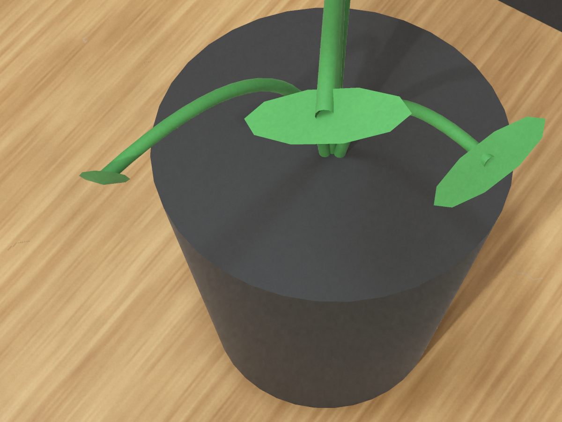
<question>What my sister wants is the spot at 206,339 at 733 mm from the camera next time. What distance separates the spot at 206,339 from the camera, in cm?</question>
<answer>61.1 cm</answer>
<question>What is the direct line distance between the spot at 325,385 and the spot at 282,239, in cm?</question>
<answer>8.5 cm</answer>
